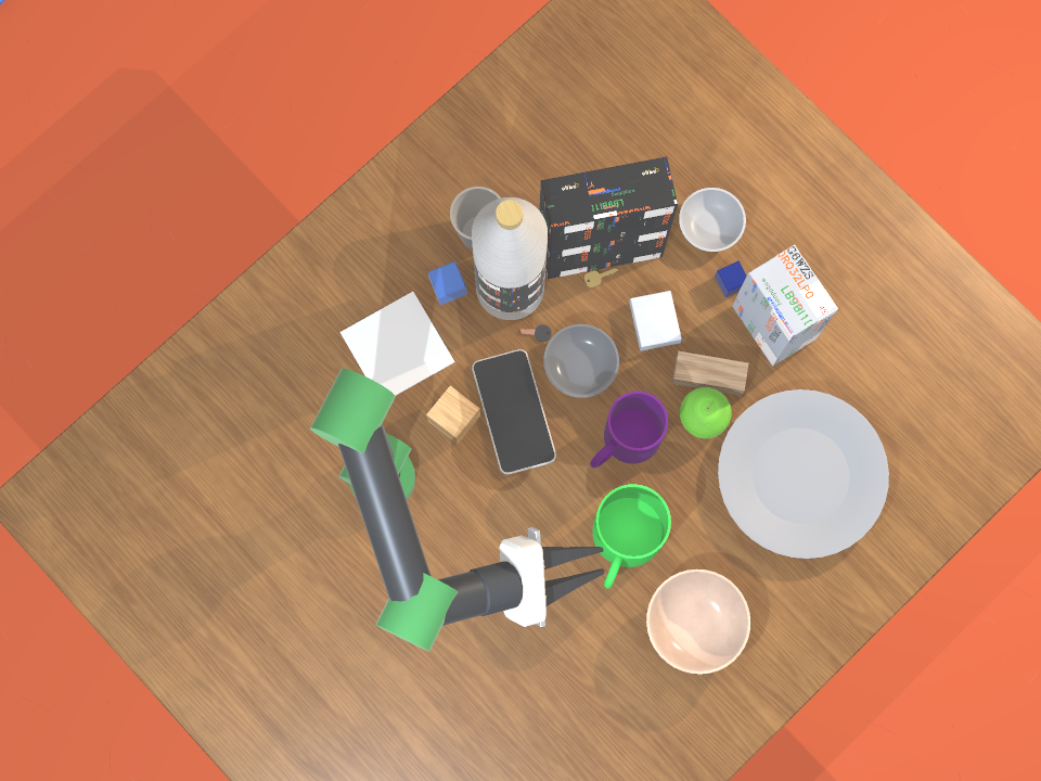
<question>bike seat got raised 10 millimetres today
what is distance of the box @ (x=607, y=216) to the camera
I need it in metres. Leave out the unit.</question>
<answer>2</answer>
